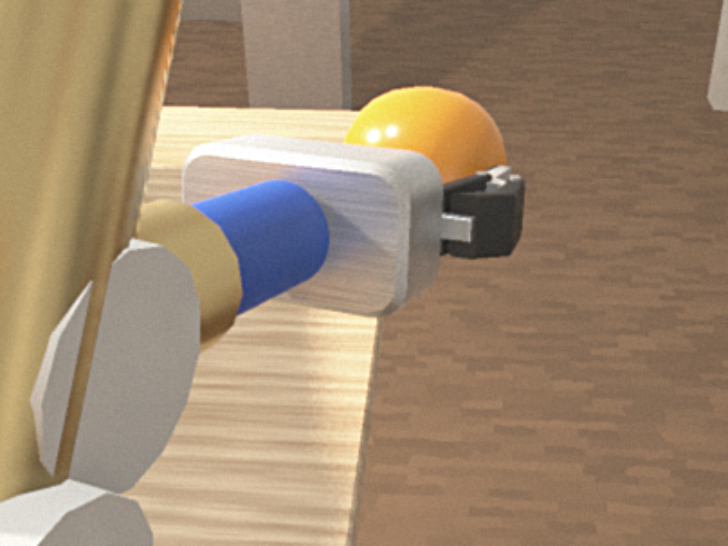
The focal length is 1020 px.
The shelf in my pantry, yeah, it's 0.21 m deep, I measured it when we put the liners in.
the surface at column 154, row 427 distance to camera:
0.271 m
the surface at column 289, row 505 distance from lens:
0.532 m
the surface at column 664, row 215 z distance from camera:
2.585 m
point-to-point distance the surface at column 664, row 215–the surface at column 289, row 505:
2.221 m
